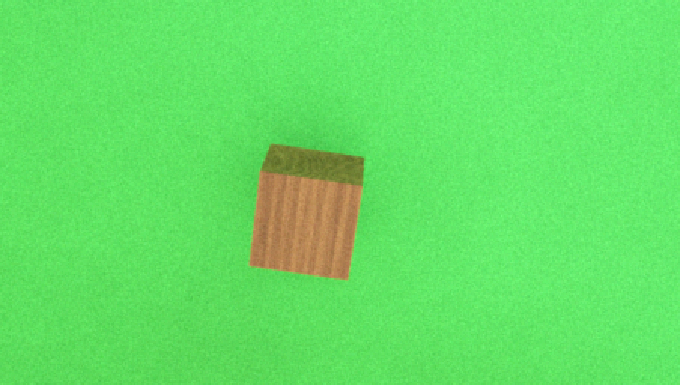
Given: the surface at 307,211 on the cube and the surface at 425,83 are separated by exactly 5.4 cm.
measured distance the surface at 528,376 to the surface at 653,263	5.6 cm
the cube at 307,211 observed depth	28.8 cm
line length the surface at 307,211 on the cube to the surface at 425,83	5.4 cm
